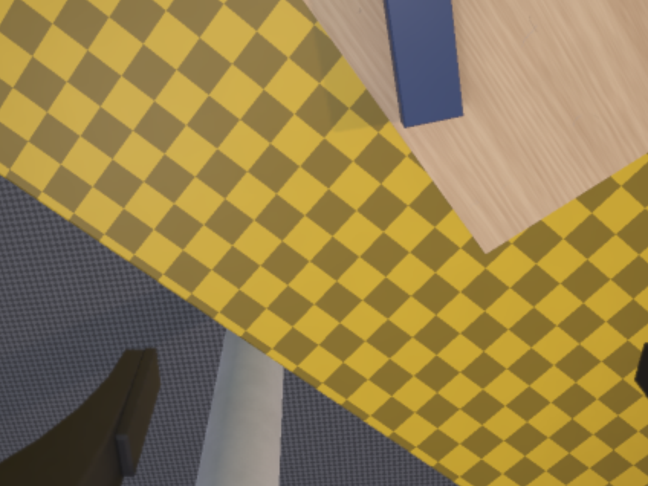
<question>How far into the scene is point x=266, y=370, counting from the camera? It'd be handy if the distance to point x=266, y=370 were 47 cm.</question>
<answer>about 82 cm</answer>
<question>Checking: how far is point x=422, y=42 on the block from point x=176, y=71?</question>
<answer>about 11 cm</answer>
